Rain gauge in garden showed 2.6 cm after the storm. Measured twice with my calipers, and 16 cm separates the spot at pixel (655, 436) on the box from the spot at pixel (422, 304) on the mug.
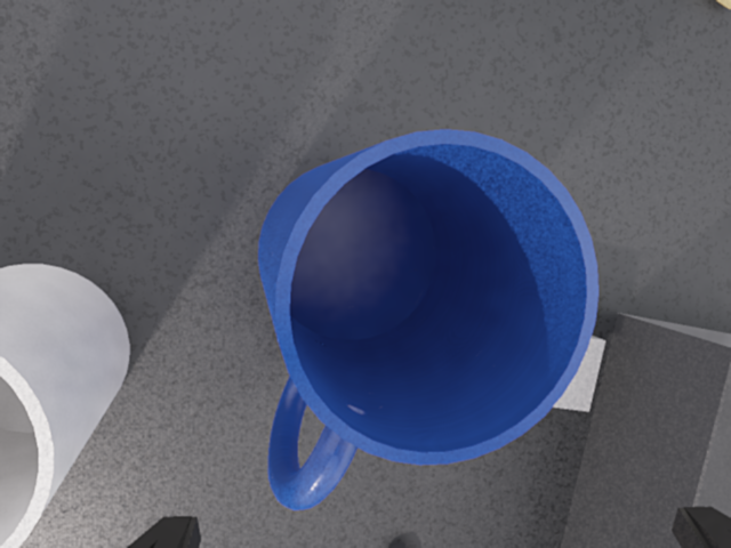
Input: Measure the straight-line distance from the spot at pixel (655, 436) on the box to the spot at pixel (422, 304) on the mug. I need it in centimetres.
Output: You said it's 16 cm.
